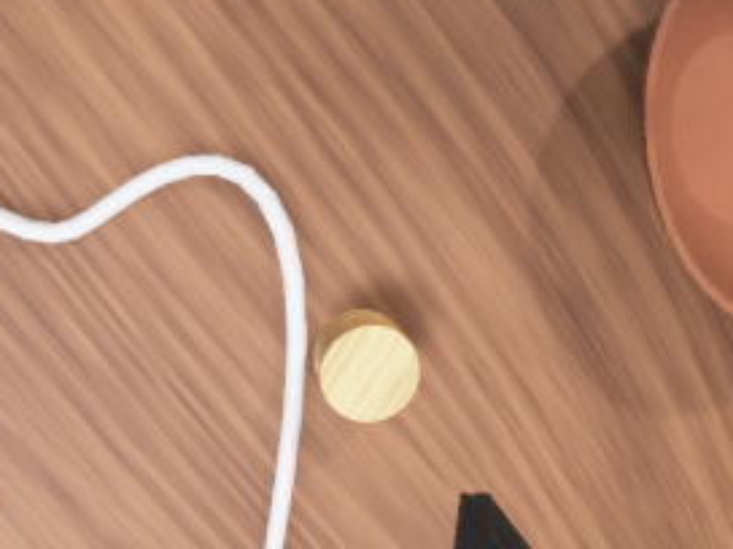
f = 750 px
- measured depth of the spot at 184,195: 8.8 in.
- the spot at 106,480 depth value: 9.3 in.
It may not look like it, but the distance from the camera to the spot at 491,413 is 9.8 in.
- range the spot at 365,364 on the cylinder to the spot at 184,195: 2.9 in.
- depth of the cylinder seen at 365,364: 8.5 in.
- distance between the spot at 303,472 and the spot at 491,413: 2.6 in.
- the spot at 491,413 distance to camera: 9.8 in.
